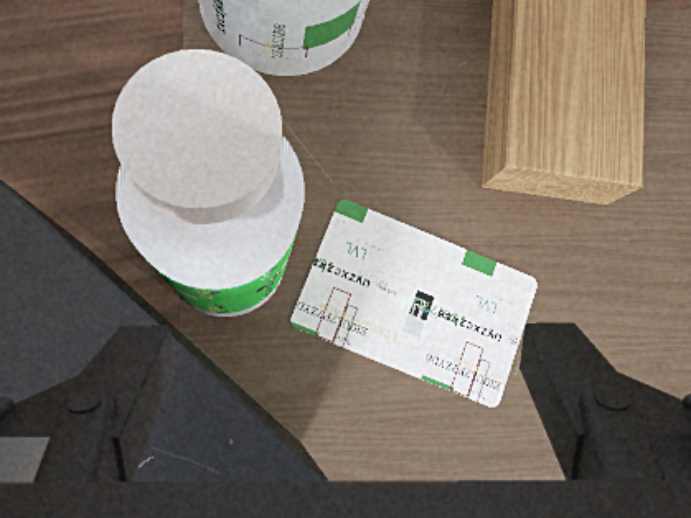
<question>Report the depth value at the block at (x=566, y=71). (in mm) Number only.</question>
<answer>255</answer>
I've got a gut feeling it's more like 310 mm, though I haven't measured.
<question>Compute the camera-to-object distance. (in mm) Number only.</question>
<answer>255</answer>
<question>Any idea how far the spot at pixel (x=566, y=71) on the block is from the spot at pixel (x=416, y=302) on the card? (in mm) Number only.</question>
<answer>105</answer>
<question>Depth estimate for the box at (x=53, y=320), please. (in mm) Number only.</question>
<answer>157</answer>
